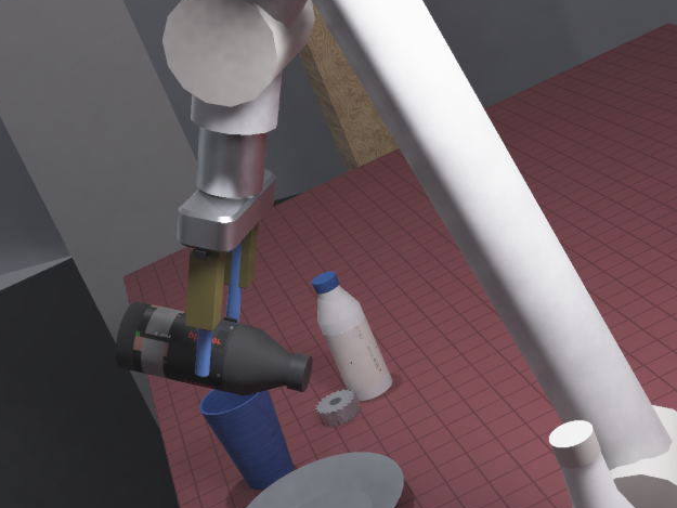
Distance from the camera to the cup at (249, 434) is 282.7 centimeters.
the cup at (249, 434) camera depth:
282.7 centimeters.
